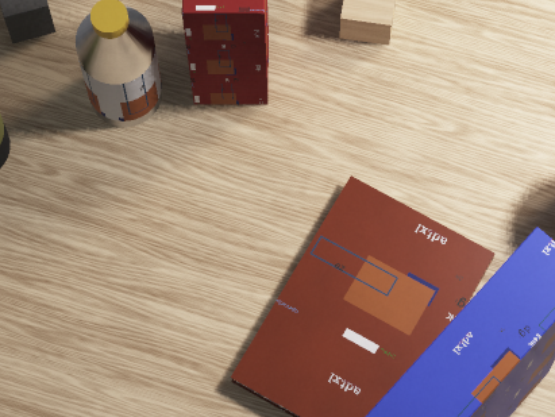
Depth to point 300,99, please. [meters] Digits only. 1.81
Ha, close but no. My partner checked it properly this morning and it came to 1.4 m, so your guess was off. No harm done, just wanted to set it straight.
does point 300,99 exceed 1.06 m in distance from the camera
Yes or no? Yes
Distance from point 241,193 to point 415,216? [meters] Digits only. 0.12
